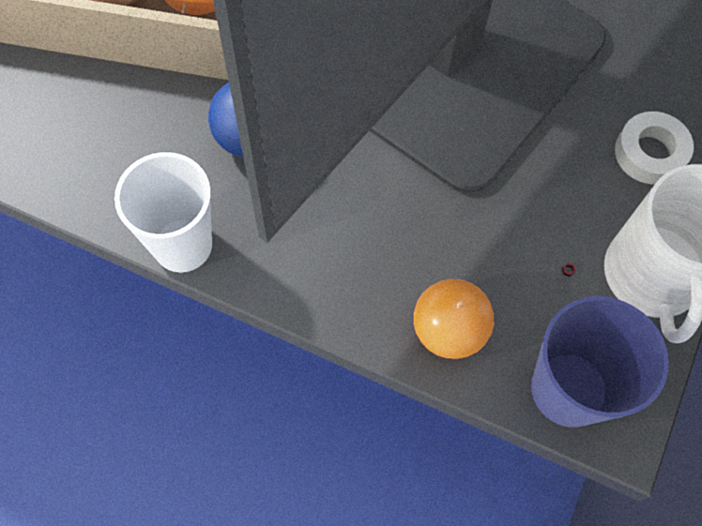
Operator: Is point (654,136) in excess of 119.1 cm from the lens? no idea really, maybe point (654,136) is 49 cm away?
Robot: No
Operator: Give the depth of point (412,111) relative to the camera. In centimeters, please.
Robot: 78.8 cm
